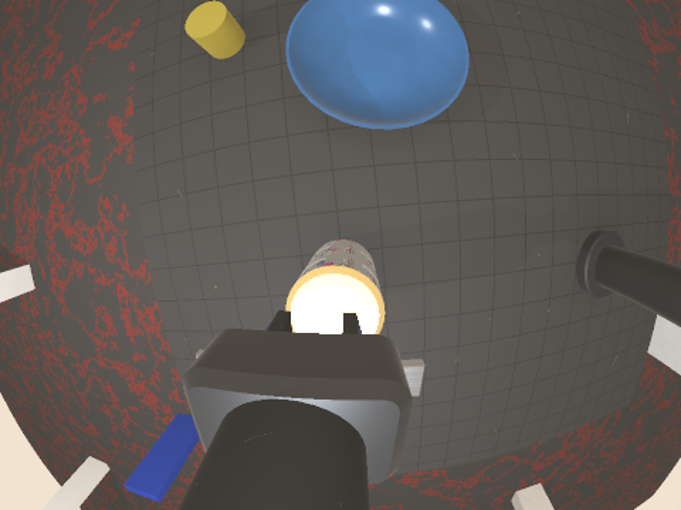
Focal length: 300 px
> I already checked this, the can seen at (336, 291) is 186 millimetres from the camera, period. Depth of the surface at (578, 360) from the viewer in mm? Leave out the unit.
319
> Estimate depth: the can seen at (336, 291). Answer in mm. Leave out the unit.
186
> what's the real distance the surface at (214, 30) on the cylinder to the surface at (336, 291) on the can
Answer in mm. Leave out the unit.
266
